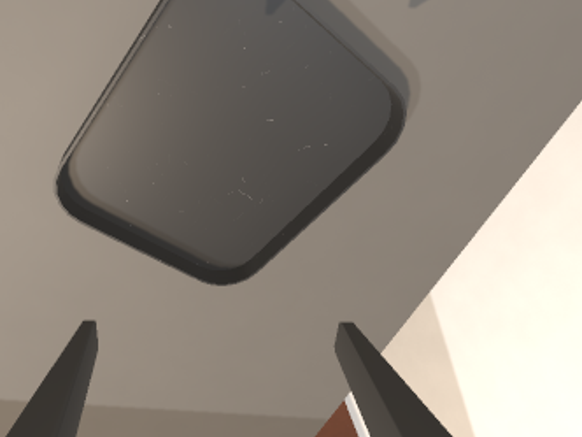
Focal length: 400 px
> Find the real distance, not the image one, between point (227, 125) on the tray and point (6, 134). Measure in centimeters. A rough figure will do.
Around 17 cm.
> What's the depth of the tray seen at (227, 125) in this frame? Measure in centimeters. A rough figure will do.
Around 30 cm.
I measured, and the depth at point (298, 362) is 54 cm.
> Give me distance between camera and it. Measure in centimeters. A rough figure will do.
54 cm.
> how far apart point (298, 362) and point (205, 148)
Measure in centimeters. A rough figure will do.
Around 33 cm.
